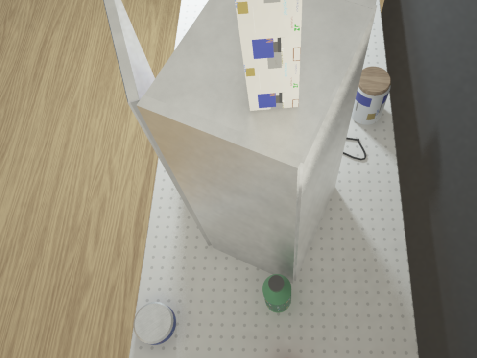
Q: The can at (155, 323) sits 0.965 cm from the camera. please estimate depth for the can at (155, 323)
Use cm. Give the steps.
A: 0.965 cm can't be right, so I'll go by the picture.
Real size ≈ 8.9 cm
Edge pixels: (136, 314), (173, 332)
Size in the image = √((173 - 136)² + (332 - 314)²) = 41 px
Focal length ≈ 460 px
Distance = focal length · real size / size in the image = 460 · 8.9 / 41 = 99.9 cm
